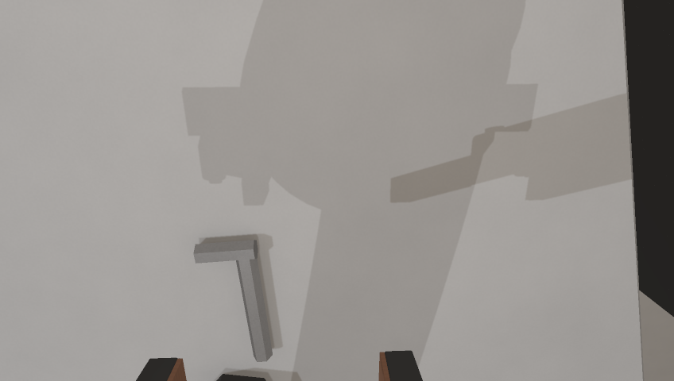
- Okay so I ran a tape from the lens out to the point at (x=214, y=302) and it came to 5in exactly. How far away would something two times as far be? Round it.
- 10in
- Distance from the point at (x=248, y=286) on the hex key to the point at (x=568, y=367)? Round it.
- 5in
